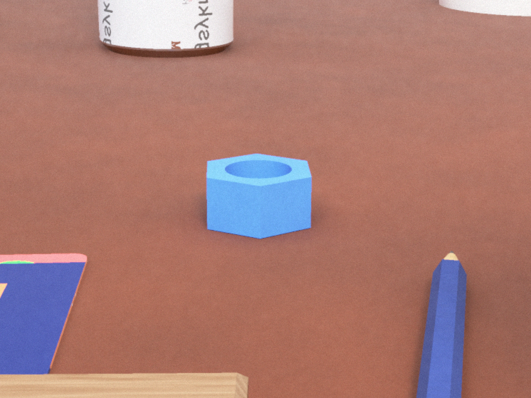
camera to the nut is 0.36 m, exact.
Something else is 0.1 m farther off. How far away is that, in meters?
0.46 m

